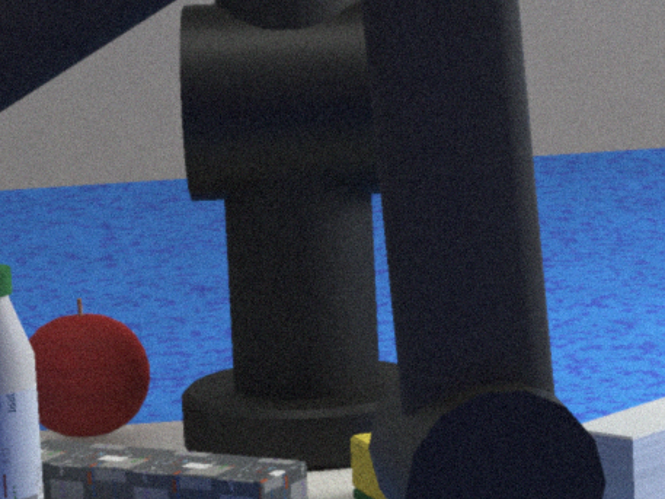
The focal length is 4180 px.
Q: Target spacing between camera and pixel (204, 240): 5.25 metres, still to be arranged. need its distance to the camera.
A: Around 3.01 metres.
